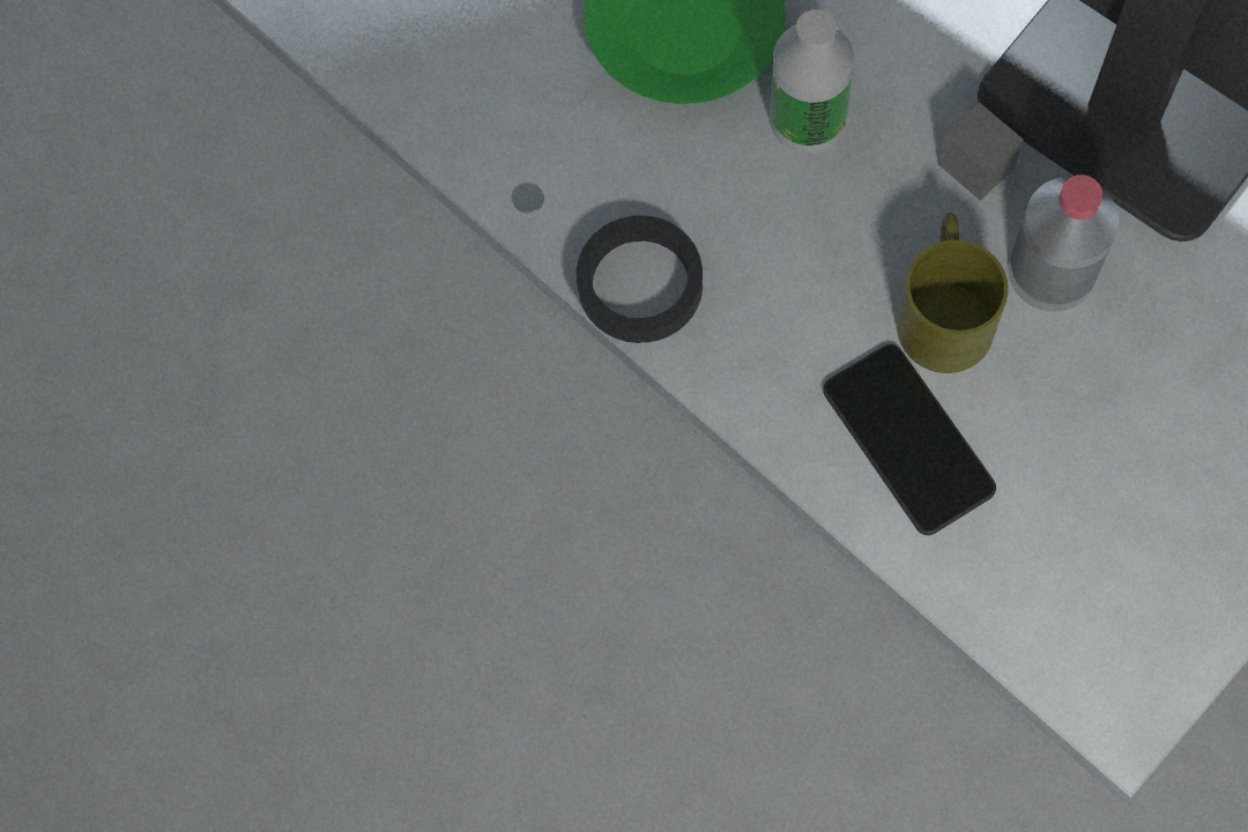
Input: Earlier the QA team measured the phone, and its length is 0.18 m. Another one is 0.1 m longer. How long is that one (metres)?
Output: 0.28 m.
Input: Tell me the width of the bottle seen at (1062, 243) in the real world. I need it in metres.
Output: 0.08 m.
